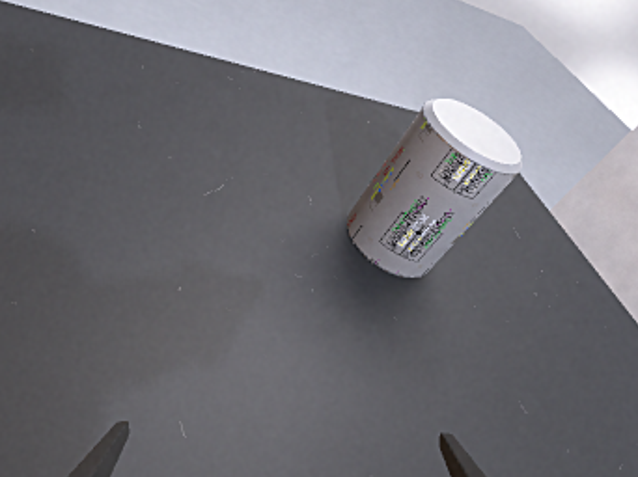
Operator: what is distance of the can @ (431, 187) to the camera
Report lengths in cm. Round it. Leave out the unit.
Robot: 35
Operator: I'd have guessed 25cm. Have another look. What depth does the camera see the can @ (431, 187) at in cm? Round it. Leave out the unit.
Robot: 35
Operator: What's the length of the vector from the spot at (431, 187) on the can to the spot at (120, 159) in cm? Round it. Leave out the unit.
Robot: 20
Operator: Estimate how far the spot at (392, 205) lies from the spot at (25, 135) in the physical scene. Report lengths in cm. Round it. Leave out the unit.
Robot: 24
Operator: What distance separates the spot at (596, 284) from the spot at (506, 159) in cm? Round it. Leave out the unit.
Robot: 26
